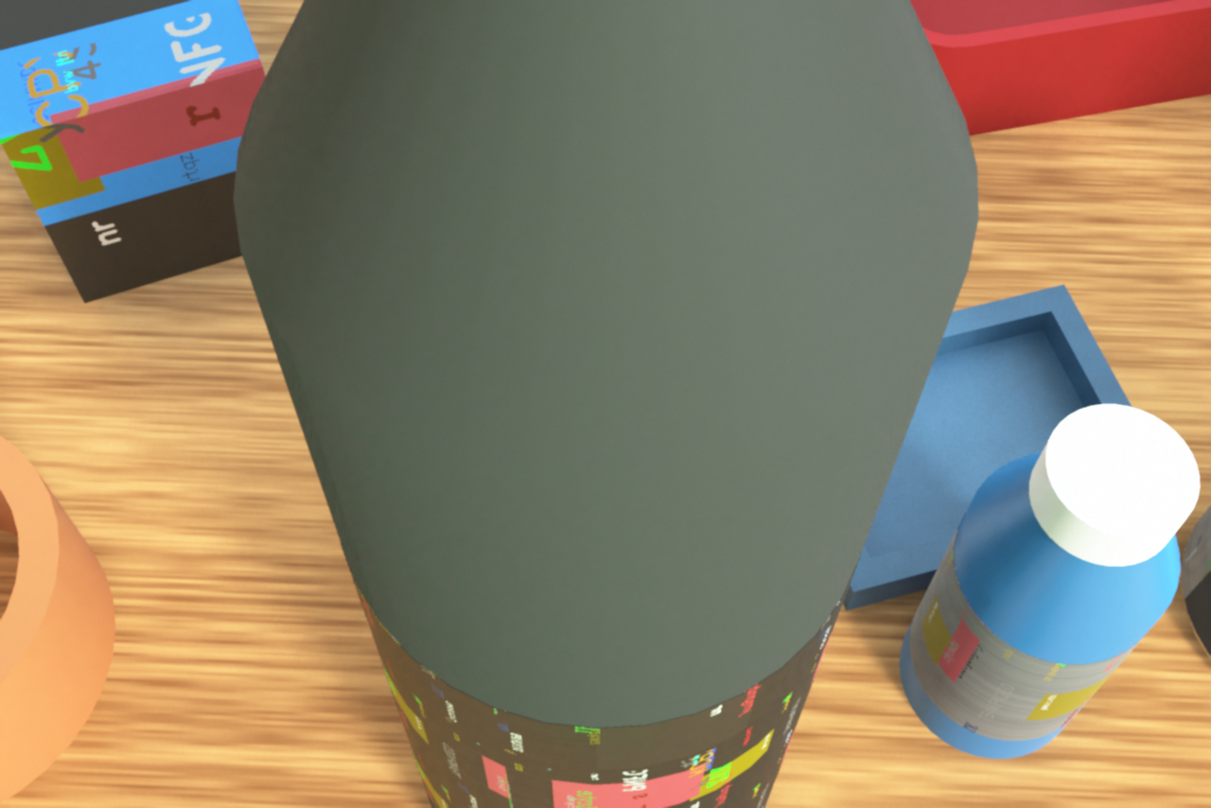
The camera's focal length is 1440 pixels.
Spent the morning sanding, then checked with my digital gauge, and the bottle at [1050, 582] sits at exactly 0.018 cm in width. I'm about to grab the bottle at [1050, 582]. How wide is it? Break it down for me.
0.018 cm can't be right, so I'll go by the picture.
Distance: about 31.3 cm
Opposite edges: (968, 510), (1132, 648)
Apparent span = sqrt((1132 - 968)^2 + (648 - 510)^2) = 214 px
True span = distance * apparent span / focal length = 31.3 * 214 / 1440 = 4.7 cm
